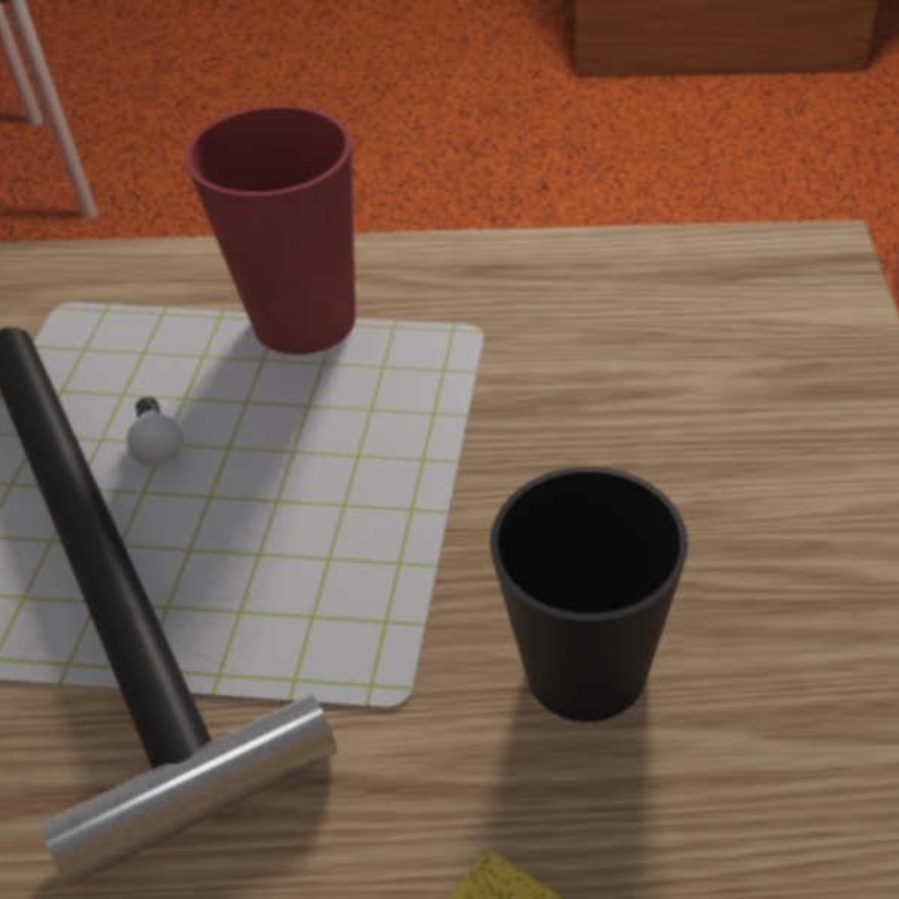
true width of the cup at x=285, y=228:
7.3 centimetres
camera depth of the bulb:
59.7 centimetres
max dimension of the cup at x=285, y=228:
13.2 centimetres
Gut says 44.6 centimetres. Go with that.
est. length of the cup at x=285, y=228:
13.2 centimetres
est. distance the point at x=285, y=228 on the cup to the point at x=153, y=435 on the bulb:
12.2 centimetres
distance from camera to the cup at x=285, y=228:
60.2 centimetres
